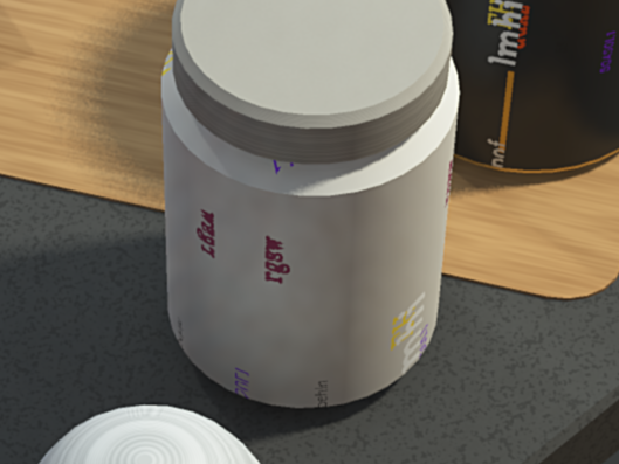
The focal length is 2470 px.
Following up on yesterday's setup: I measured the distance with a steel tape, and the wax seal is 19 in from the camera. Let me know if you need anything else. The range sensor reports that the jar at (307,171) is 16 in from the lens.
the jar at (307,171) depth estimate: 16 in
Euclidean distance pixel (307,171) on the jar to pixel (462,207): 4 in
